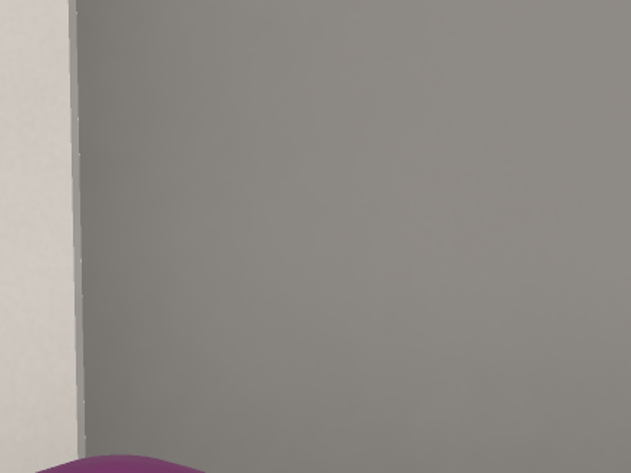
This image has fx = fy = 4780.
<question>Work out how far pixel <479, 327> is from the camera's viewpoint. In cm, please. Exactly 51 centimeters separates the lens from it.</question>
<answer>51</answer>
